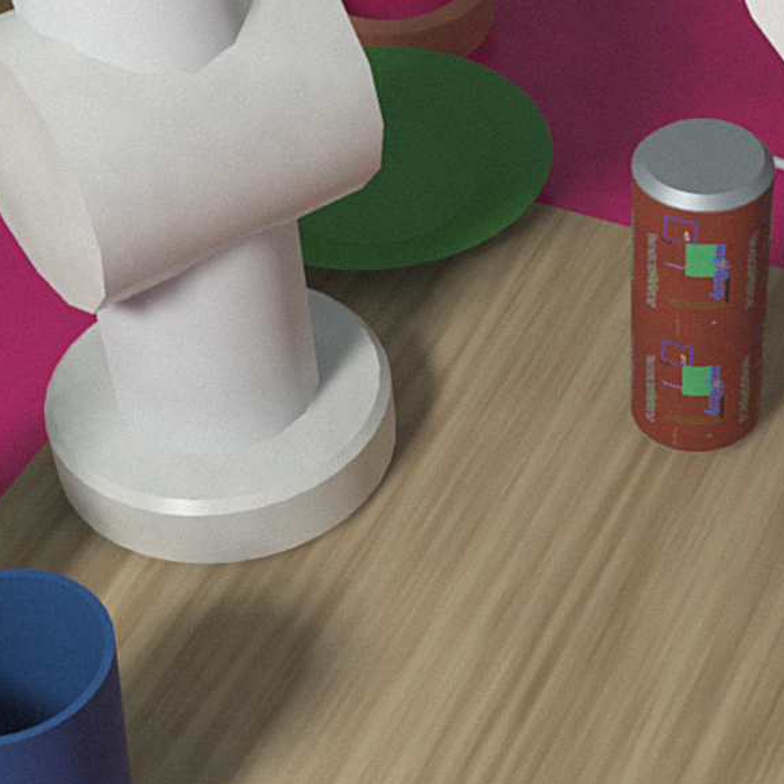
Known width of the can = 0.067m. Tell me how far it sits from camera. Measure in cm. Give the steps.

Real size ≈ 6.7 cm (given)
Edges: (632, 285), (767, 286)
Apparent size = sqrt((767 - 632)^2 + (286 - 285)^2) = 135 px
Focal length ≈ 2210 px
Distance = focal length * real size / apparent size = 2210 * 6.7 / 135 = 109.7 cm
